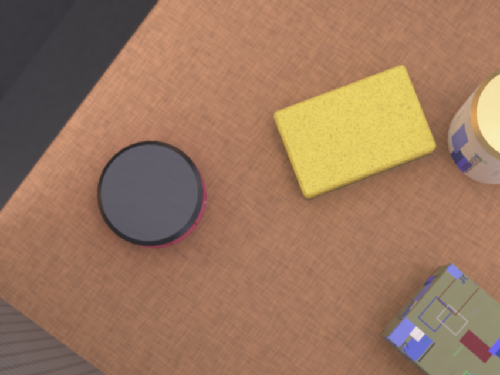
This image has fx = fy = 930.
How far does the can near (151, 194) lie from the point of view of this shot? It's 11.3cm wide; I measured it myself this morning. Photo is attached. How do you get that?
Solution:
True size = 11.3 cm (as stated)
Edges: (97, 194), (206, 194)
Size in the image = 206 - 97 = 109 px
Distance from the camera = focal length × true size / size in the image = 930 × 11.3 / 109 = 96.4 cm
